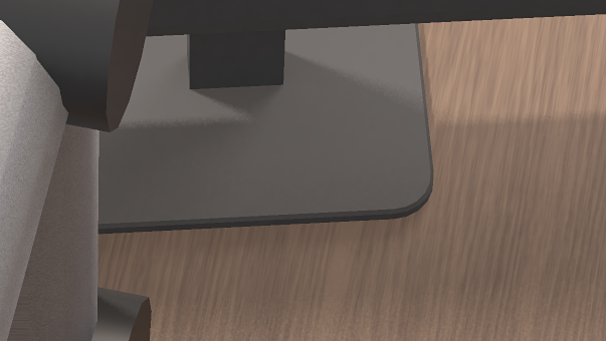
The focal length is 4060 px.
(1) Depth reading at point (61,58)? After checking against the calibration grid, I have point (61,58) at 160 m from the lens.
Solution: I think there's been a mix-up: it looks like 1.77 m, not 160 m.
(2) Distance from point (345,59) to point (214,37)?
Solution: I'd say 0.1 m.
